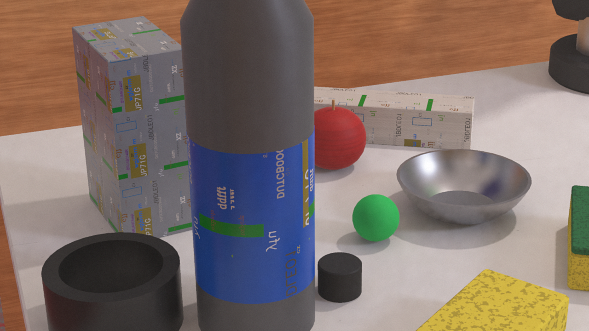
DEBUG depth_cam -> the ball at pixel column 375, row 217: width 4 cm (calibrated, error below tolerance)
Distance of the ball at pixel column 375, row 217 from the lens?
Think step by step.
Physical size = 4.0 cm (given)
Edge pixels: (352, 217), (399, 217)
Apparent size = 399 - 352 = 47 px
Focal length ≈ 1060 px
Depth = focal length · physical size / apparent size = 1060 · 4.0 / 47 = 90.2 cm
